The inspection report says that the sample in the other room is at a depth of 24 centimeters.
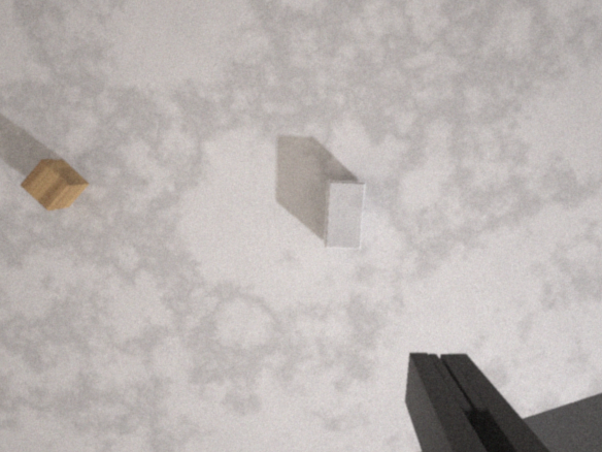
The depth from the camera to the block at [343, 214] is 30 centimeters.
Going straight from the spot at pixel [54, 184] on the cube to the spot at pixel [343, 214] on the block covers 24 centimeters.
